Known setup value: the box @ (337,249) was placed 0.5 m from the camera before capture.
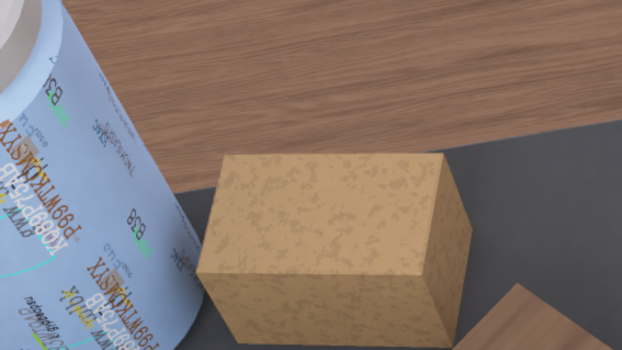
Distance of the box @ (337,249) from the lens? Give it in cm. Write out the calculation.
Distance from the camera = 50.0 cm (given)
There's nothing to calculate: the depth is 50.0 cm.
